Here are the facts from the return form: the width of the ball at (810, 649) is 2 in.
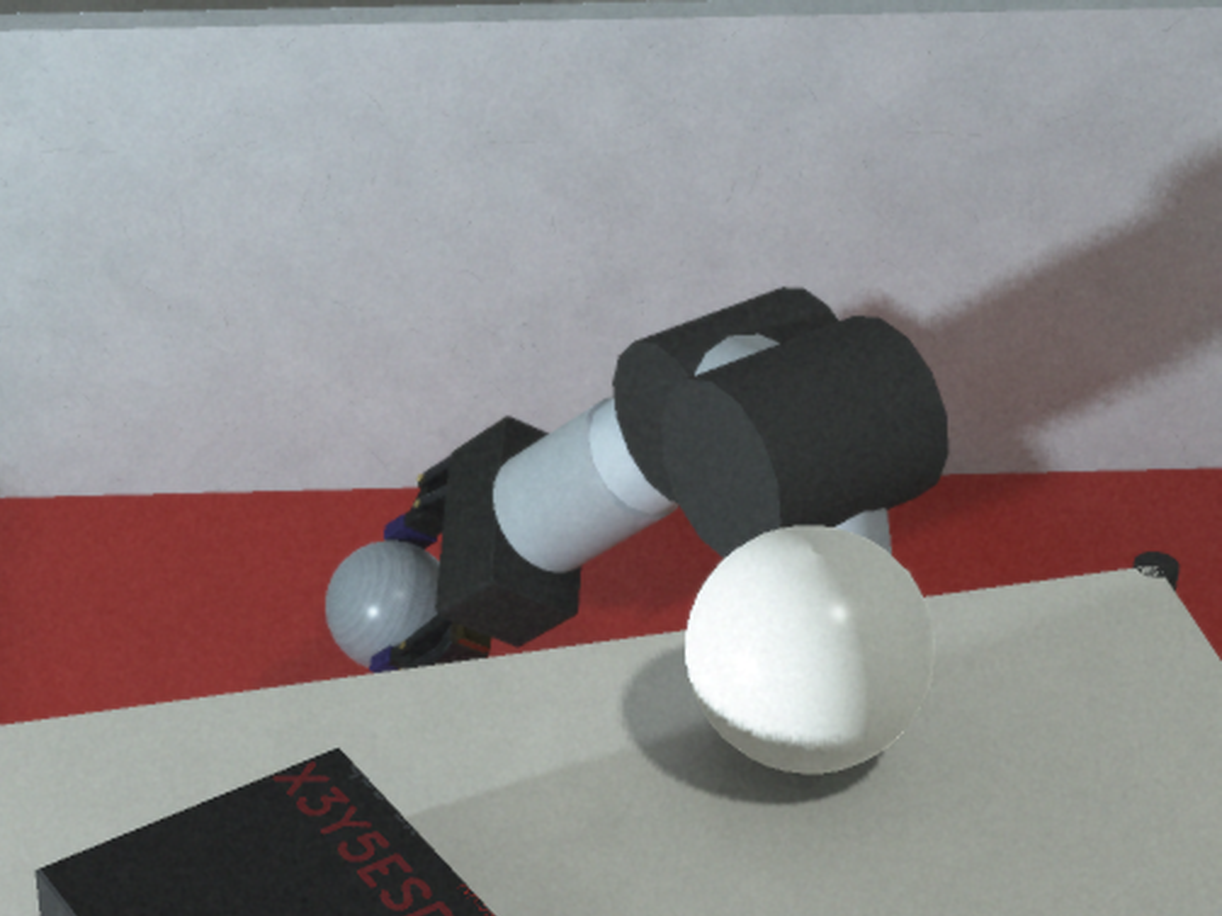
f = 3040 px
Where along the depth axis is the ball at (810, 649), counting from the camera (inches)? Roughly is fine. Around 24 in.
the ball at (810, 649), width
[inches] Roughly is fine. 2 in.
